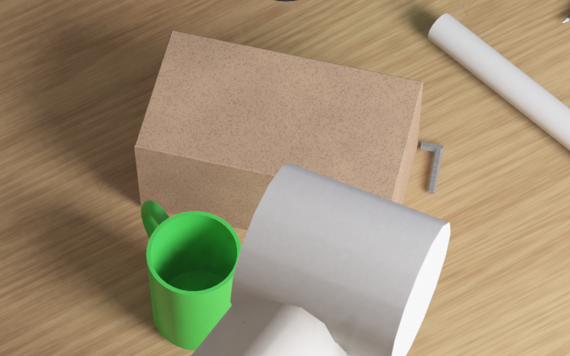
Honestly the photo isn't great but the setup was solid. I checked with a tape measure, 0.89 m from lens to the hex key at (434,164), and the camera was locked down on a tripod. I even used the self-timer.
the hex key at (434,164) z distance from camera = 0.89 m
